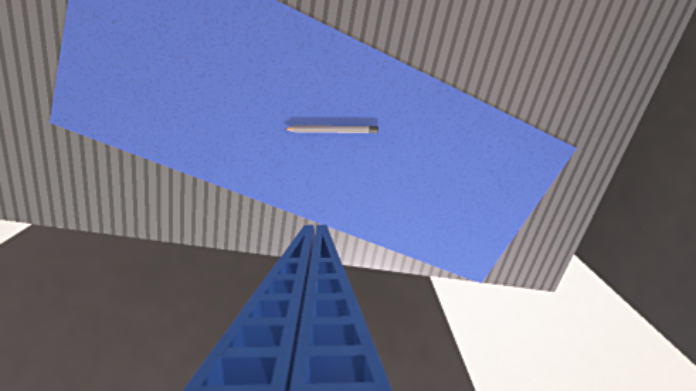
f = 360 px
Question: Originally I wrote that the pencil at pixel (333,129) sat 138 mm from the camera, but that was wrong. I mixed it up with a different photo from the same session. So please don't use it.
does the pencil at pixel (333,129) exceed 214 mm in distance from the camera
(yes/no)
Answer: Yes

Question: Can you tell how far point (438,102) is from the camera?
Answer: 414 mm

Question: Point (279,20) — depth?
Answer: 372 mm

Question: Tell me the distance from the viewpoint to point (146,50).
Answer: 379 mm

